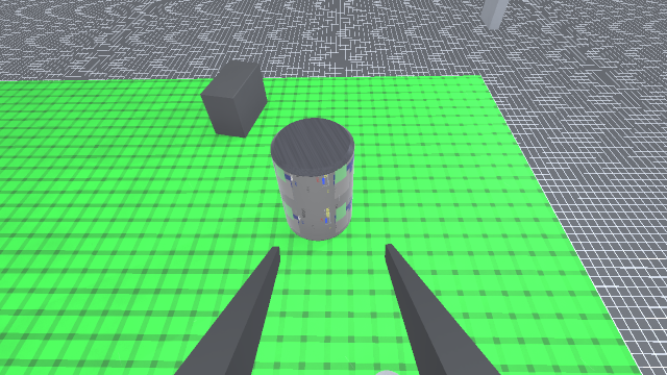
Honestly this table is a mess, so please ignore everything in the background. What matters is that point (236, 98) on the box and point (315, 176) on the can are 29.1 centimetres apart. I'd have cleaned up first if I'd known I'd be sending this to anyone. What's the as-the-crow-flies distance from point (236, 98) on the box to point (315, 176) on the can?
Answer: 29.1 centimetres
